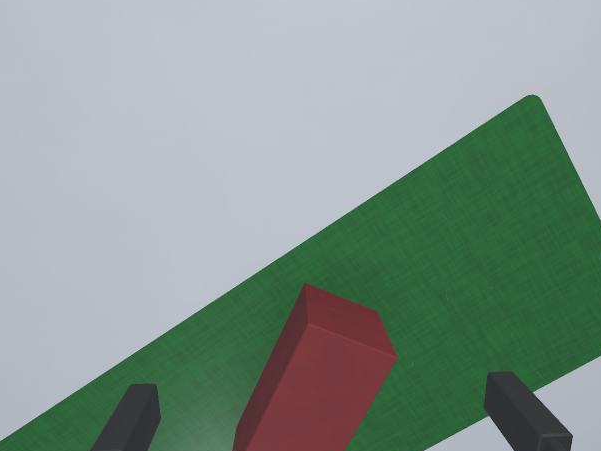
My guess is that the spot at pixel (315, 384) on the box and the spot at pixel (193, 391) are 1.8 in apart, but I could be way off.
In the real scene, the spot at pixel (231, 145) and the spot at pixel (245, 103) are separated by 1.1 in, point to point.
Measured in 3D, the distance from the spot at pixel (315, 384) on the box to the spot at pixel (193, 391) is 4.8 in.
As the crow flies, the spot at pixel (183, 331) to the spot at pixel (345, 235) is 5.6 in.
